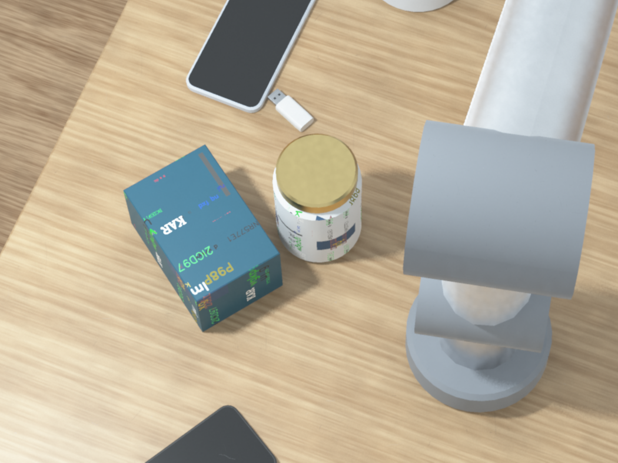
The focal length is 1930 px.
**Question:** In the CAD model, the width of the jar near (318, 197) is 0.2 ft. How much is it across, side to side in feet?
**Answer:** 0.2 ft

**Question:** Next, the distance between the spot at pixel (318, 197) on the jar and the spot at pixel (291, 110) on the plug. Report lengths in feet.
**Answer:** around 0.5 ft

